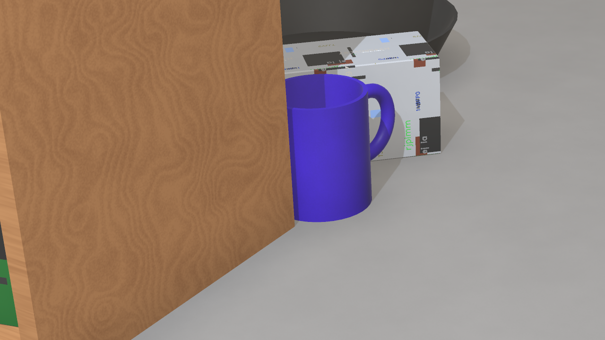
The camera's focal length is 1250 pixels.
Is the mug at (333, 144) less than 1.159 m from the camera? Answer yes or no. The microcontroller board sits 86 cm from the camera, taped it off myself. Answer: Yes
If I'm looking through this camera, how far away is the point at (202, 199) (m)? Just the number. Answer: 0.721
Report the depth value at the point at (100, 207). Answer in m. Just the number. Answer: 0.65
